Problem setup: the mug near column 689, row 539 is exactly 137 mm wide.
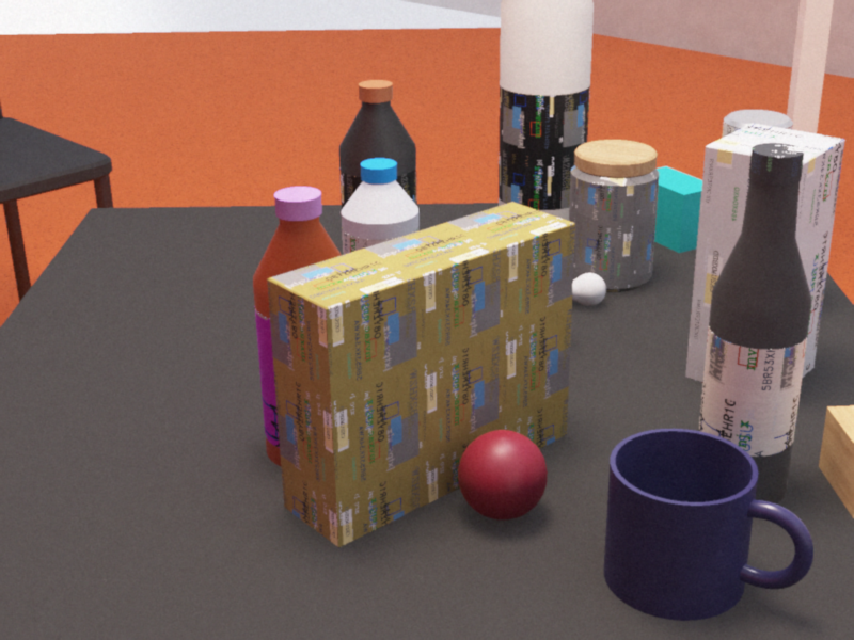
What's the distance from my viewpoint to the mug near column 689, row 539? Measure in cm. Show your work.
Physical size ≈ 13.7 cm, as given
Edges: (606, 520), (809, 532)
Size in pixels = √((809 - 606)² + (532 - 520)²) = 203 px
Focal length ≈ 1200 px
Depth = focal length × physical size / size in pixels = 1200 × 13.7 / 203 = 81.0 cm
